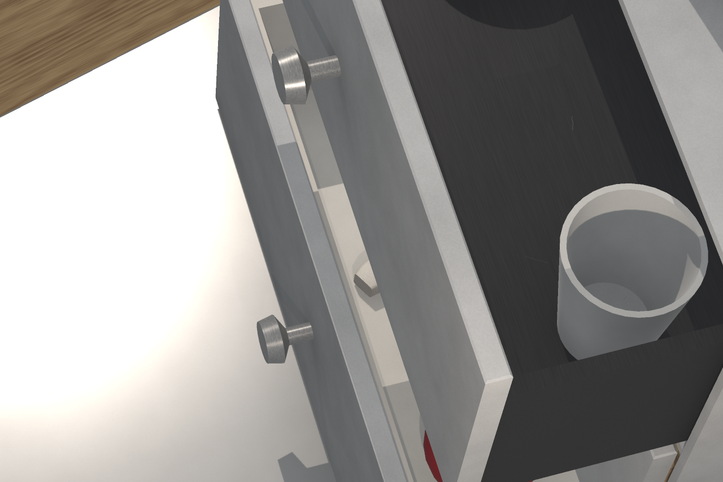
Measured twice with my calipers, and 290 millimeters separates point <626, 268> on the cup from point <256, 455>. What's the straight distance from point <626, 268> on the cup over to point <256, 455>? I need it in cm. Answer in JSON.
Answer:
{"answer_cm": 29}
